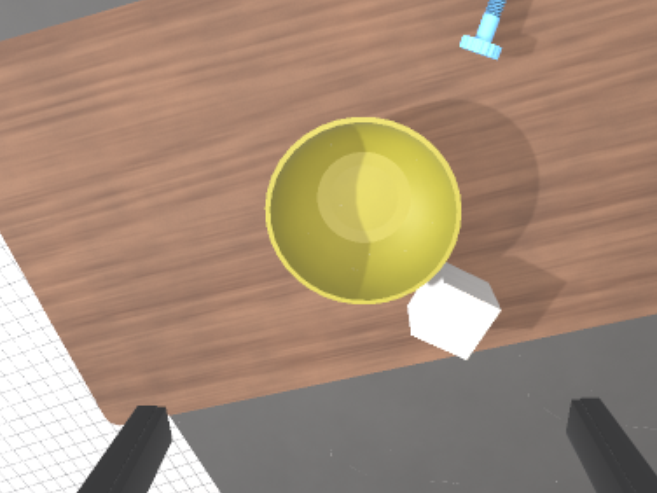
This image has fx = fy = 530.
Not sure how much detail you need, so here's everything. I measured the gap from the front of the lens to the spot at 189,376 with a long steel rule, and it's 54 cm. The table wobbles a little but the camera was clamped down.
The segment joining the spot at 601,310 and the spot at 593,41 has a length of 24 cm.
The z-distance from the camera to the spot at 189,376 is 54 cm.
